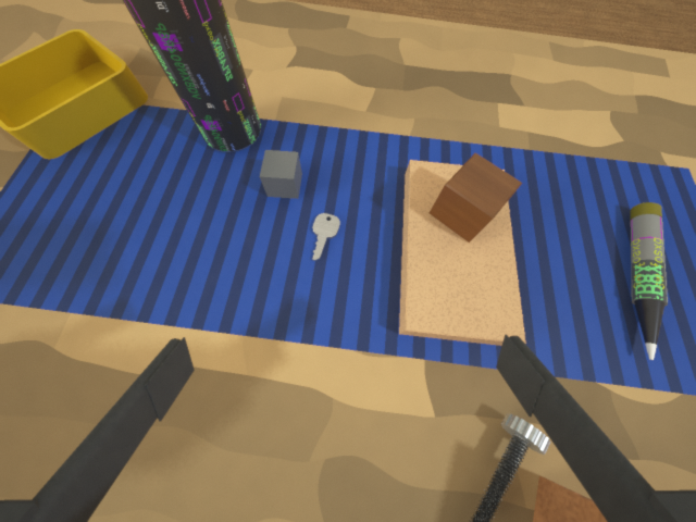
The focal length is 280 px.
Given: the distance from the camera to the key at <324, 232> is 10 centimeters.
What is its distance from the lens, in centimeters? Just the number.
10

